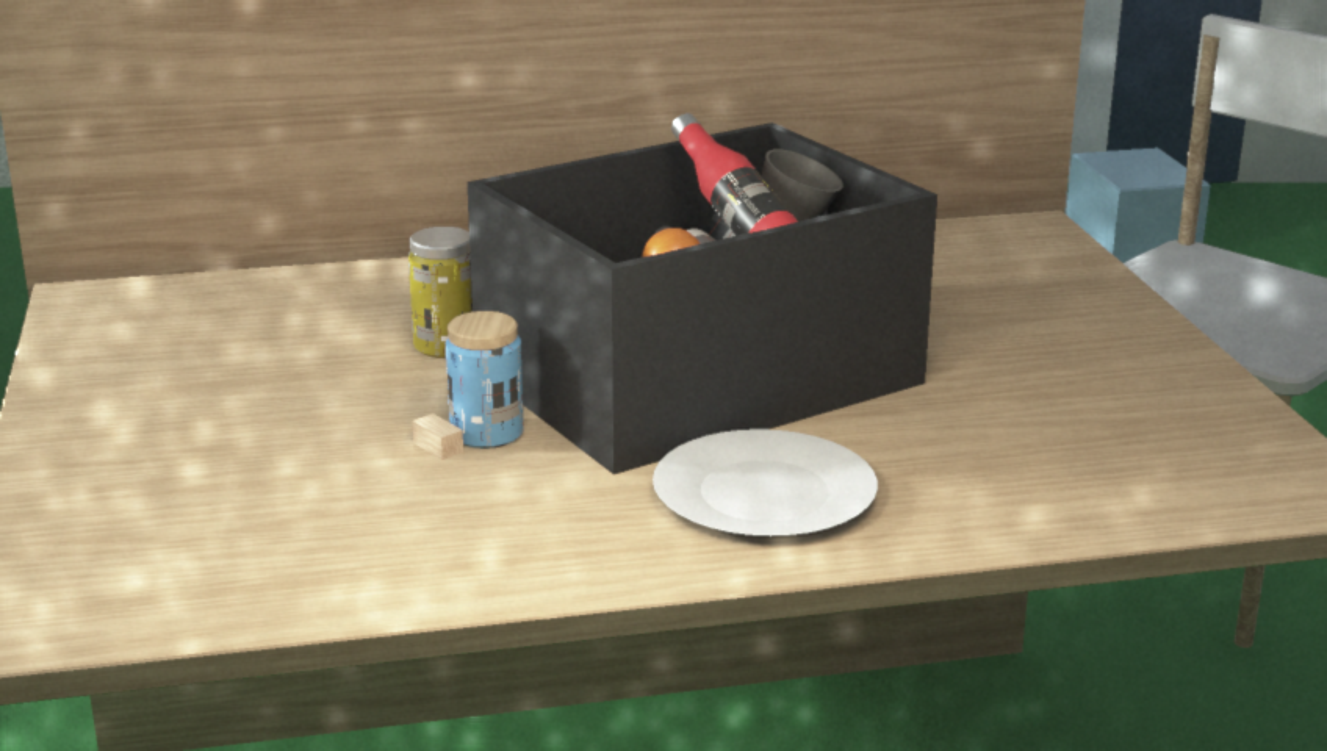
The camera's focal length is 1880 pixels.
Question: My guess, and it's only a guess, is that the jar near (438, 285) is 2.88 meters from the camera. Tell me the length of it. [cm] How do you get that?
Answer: Depth: about 210.7 cm
Edges: (438, 227), (443, 357)
Apparent span = sqrt((443 - 438)^2 + (357 - 227)^2) = 130 px
Actual span = depth * apparent span / focal length = 210.7 * 130 / 1880 = 14.6 cm
